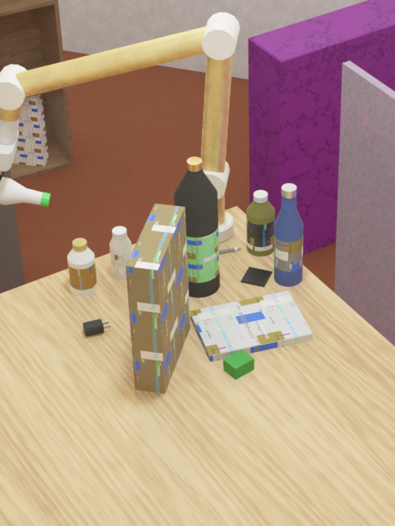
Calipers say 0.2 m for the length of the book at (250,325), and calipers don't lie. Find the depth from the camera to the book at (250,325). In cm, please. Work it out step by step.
Actual size = 20.0 cm (your figure)
Edge pixels: (198, 336), (301, 314)
Size in the image = √((301 − 198)² + (336 − 314)²) = 105 px
Focal length ≈ 1420 px
Depth = focal length × actual size ÷ size in the image = 1420 × 20.0 ÷ 105 = 270.5 cm
